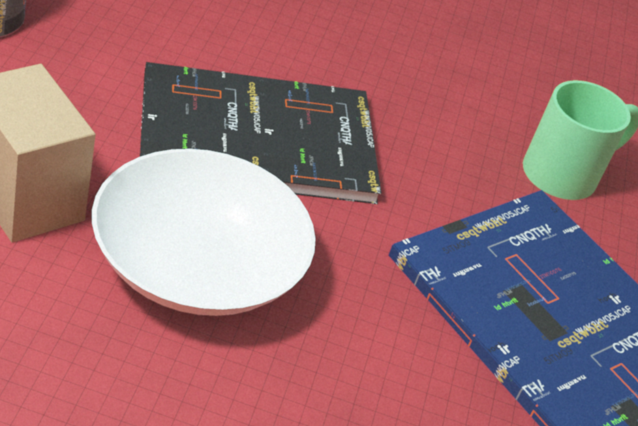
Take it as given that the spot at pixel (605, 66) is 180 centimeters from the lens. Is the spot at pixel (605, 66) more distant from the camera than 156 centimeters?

Yes.

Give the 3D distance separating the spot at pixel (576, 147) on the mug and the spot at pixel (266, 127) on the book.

Straight line: 37 centimeters.

